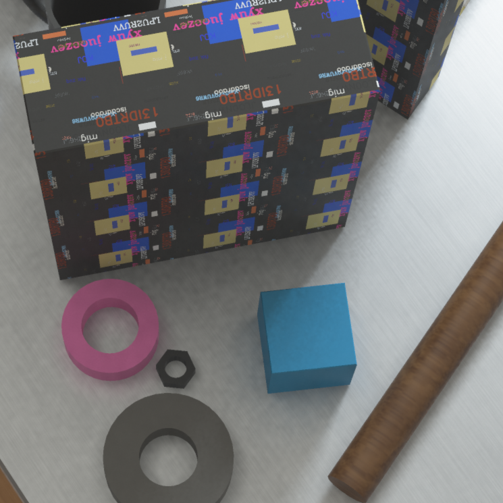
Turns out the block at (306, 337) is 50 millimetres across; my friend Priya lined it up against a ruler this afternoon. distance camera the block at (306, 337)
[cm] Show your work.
Actual span ≈ 5.0 cm, as given
Endpoints: (261, 343), (352, 333)
Span in the image = √((352 - 261)² + (343 - 333)²) = 92 px
Focal length ≈ 1920 px
Distance = focal length × actual span / span in the image = 1920 × 5.0 / 92 = 104.3 cm
